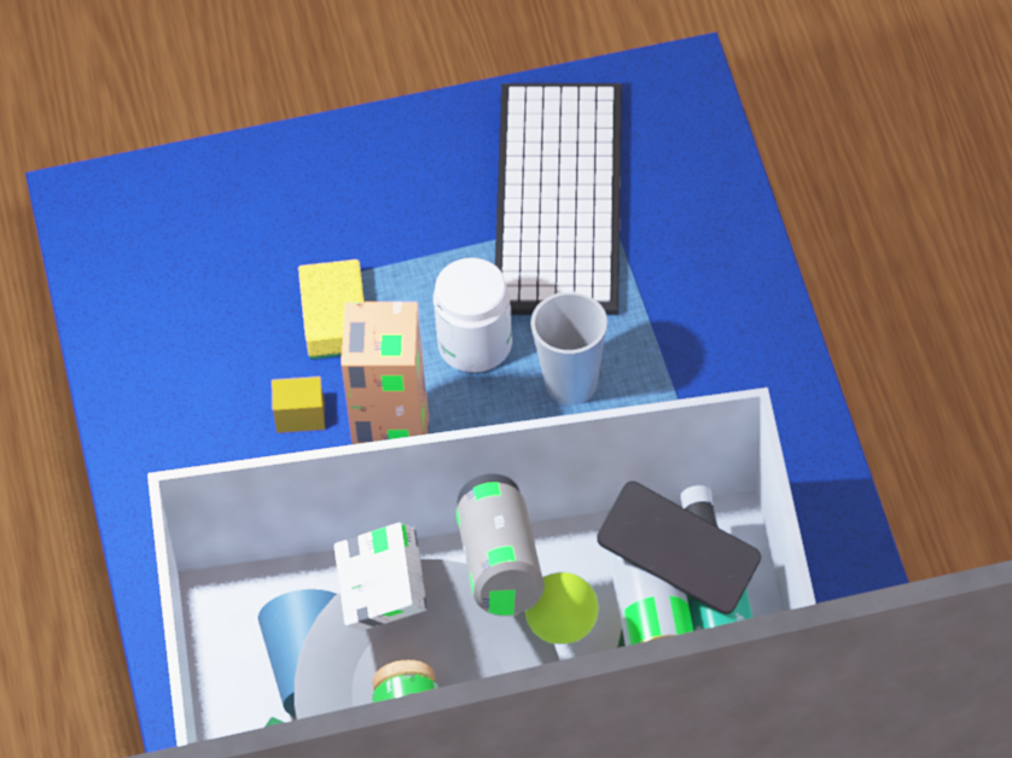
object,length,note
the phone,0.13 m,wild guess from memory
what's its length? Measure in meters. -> 0.15 metres
